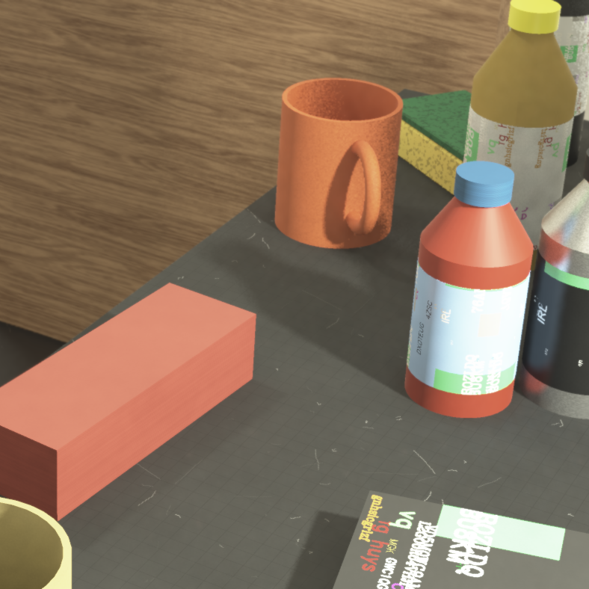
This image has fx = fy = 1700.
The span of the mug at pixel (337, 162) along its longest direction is 11.7 cm.
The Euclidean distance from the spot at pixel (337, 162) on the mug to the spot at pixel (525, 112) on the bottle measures 12.2 cm.
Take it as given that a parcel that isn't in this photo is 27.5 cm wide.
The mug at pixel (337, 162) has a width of 7.6 cm.
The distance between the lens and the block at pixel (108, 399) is 85 cm.
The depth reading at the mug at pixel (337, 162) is 107.1 cm.
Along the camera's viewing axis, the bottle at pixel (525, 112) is 102.4 cm out.
